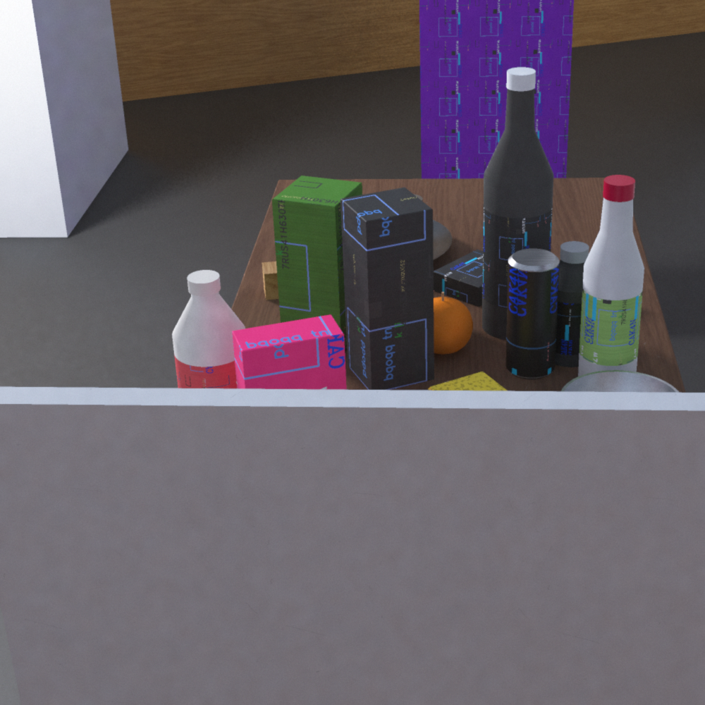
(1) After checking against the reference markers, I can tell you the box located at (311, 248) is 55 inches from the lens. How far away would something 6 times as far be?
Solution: 330 inches
